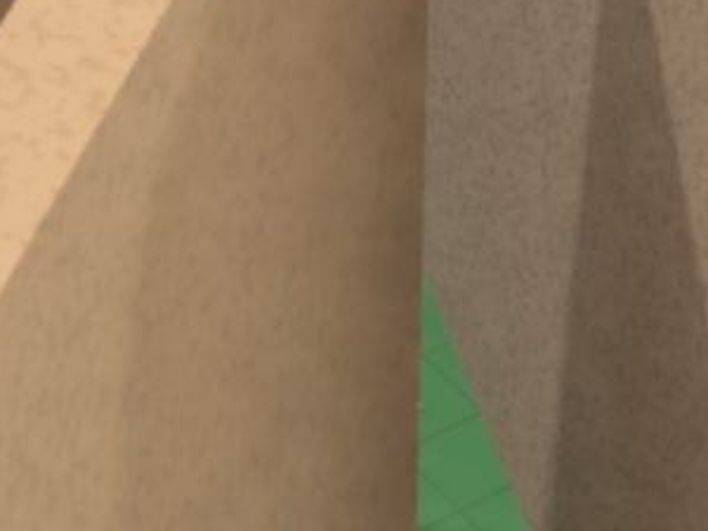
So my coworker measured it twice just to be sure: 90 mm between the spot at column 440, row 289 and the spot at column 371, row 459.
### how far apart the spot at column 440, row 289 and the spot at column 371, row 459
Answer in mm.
90

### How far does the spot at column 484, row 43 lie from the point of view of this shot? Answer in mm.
589

